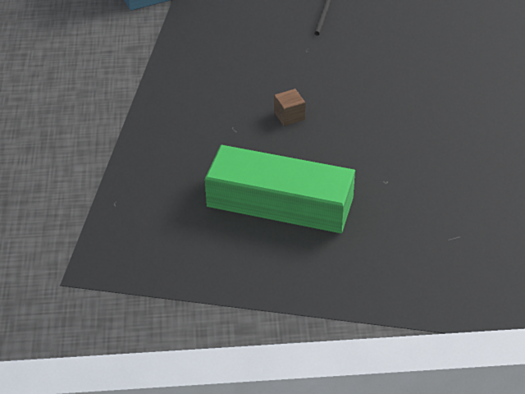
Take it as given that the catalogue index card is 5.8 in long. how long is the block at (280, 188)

Maybe 4.5 in.

